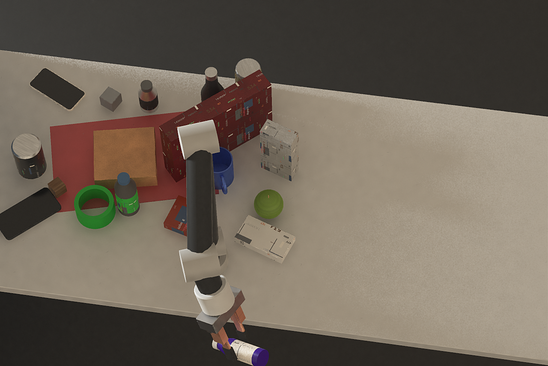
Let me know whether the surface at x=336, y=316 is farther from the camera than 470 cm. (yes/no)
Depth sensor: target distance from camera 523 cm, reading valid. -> yes
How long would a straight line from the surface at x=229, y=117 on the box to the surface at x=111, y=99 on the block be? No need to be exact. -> 49 cm
